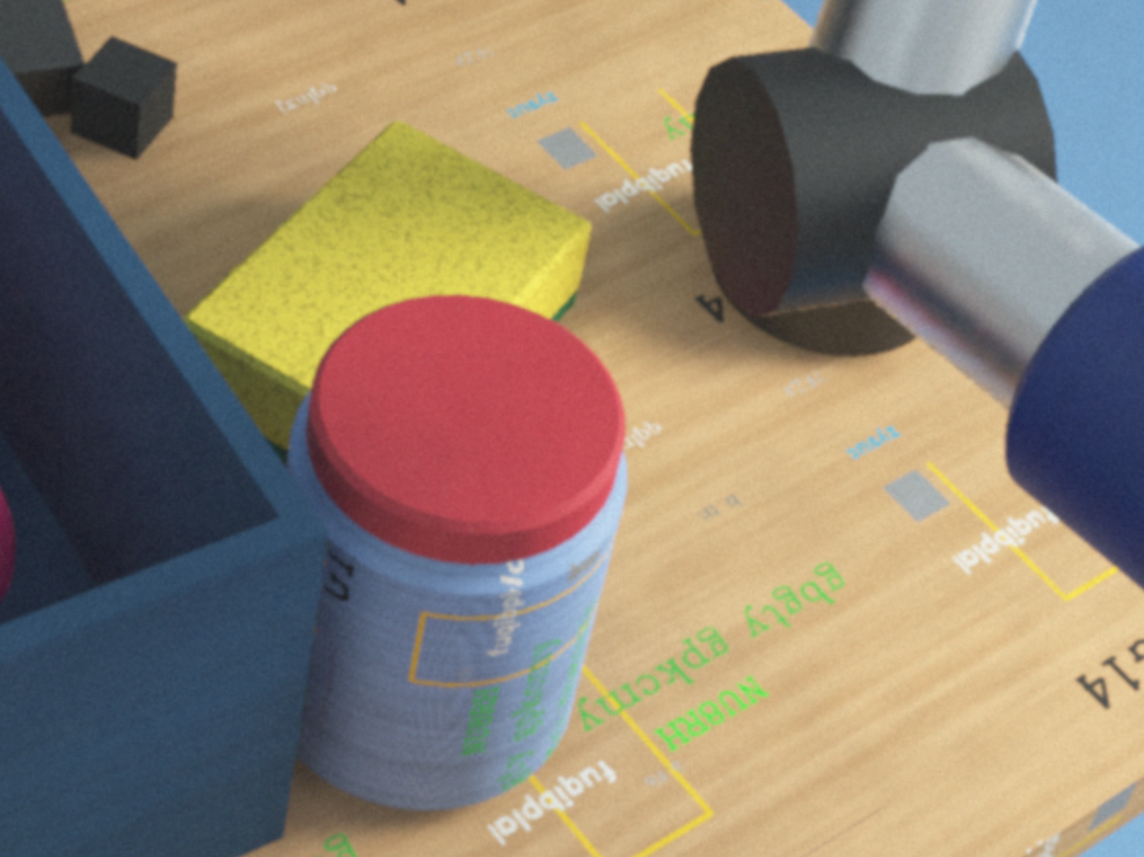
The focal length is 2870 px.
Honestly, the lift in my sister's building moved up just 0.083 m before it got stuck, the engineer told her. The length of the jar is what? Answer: 0.129 m
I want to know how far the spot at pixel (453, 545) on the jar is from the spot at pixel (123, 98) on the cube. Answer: 0.26 m
